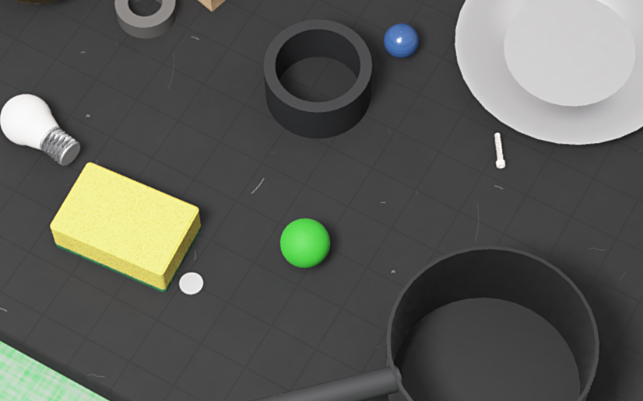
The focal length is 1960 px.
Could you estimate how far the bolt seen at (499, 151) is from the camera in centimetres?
175
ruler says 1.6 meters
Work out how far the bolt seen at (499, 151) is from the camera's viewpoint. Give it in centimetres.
160
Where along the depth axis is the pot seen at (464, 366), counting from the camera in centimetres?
152
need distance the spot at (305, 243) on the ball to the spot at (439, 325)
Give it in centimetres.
12
